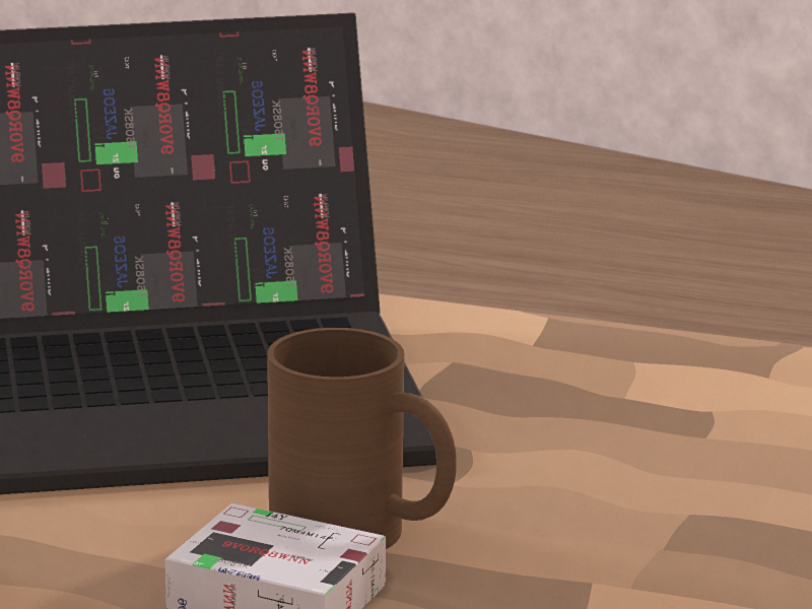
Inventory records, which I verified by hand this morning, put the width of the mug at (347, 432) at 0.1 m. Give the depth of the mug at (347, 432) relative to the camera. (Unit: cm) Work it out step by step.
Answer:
Real span = 10.0 cm (from the question)
Opposite edges: (268, 438), (453, 438)
Apparent span = 453 - 268 = 185 px
Focal length ≈ 2530 px
Depth = focal length · real span / apparent span = 2530 · 10.0 / 185 = 136.8 cm
